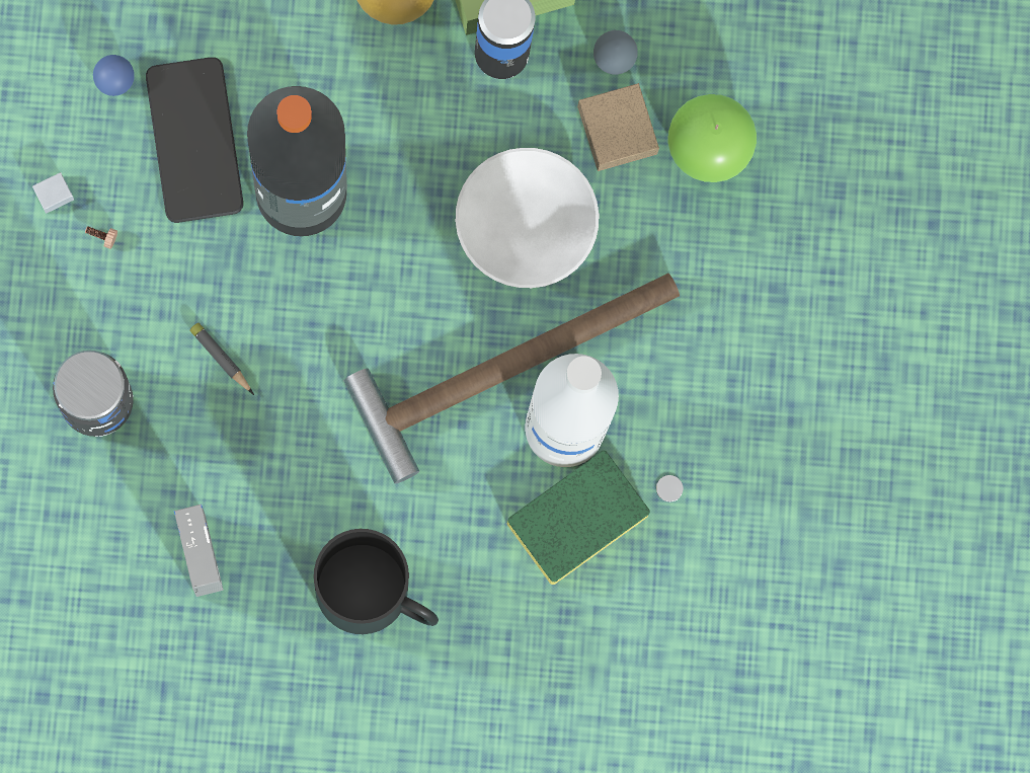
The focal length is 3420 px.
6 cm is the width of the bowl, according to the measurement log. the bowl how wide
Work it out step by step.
True size = 6.0 cm (given)
There's nothing to calculate: the width is 6.0 cm.
